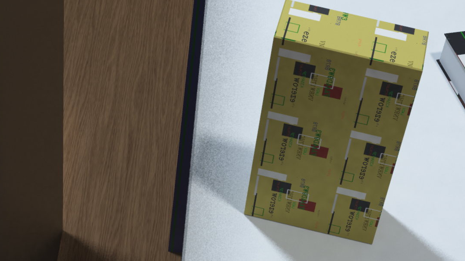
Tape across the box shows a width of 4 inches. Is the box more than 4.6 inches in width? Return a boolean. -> False
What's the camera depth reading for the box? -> 32.6 inches.
